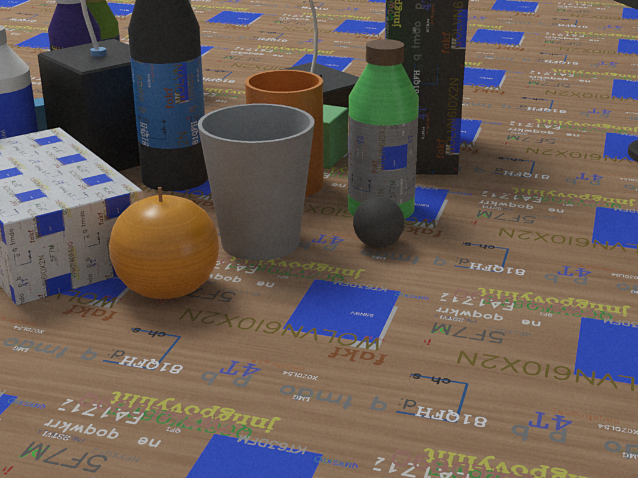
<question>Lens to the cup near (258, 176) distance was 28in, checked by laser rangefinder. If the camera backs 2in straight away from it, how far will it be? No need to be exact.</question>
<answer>30in.</answer>
